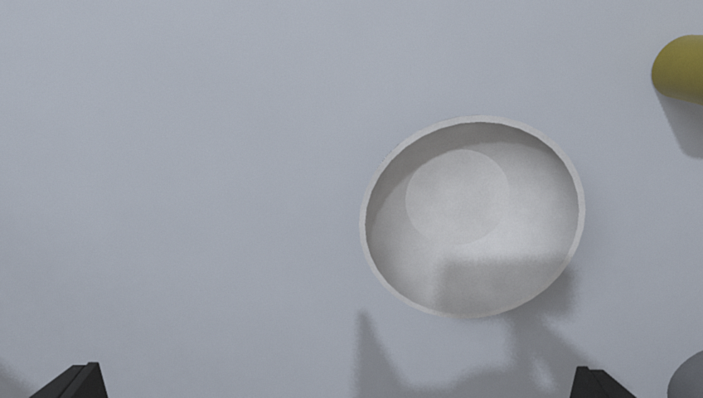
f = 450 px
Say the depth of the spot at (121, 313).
About 29.8 cm from the camera.
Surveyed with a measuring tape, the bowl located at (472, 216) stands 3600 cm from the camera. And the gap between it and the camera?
3600 cm can't be right. It looks like about 25.7 cm.
